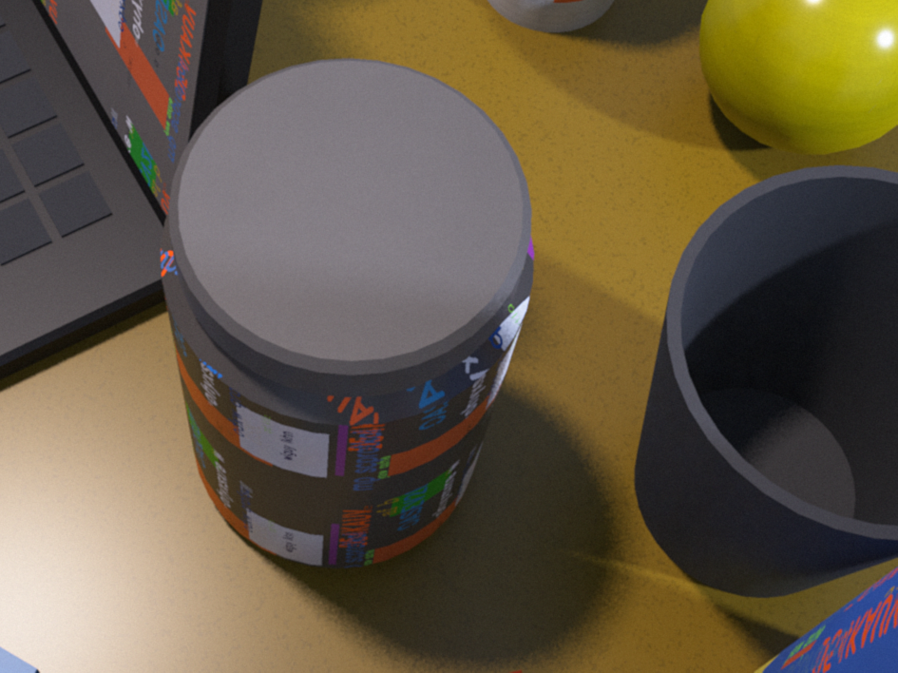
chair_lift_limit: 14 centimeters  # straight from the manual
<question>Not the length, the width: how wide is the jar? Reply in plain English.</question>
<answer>The true width of the jar is 7.3 centimeters.</answer>
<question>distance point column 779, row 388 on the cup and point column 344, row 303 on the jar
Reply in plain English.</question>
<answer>From point column 779, row 388 on the cup to point column 344, row 303 on the jar it is 17.7 centimeters.</answer>
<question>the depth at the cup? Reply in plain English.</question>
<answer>The z-distance from the camera to the cup is 39.8 centimeters.</answer>
